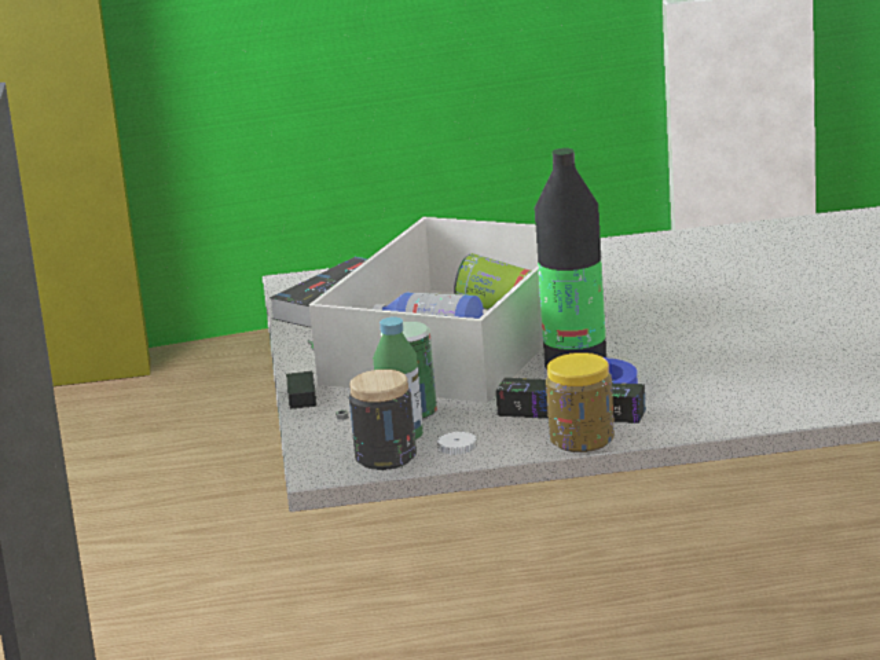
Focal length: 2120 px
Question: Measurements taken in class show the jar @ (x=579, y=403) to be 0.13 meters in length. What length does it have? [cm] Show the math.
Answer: True size ≈ 13.0 cm (as stated)
So the length is 13.0 cm.
